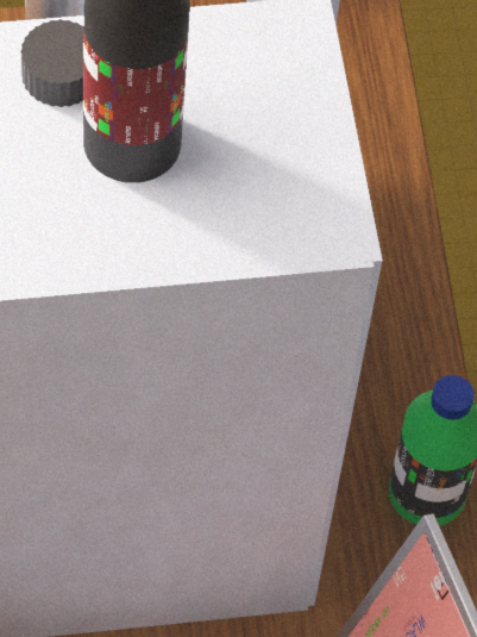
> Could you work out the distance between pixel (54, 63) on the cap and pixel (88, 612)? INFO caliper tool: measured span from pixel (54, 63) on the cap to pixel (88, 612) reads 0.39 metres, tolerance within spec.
Straight line: 0.39 metres.
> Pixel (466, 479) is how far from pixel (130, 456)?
I get 0.27 metres.
